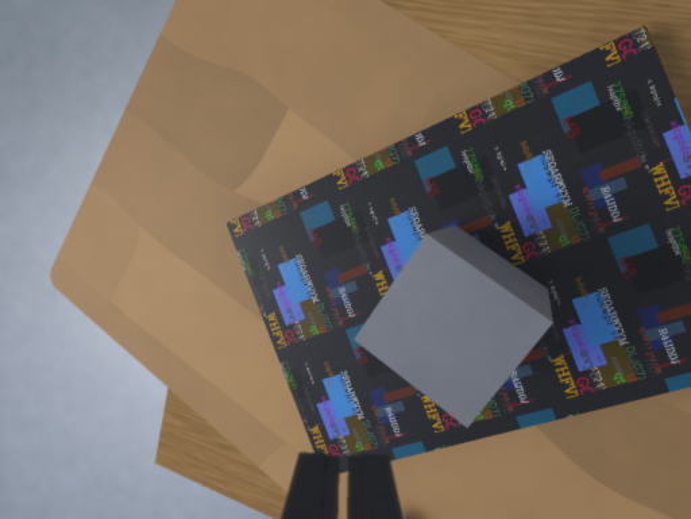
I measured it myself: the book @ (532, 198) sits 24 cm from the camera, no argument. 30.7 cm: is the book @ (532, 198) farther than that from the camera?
No
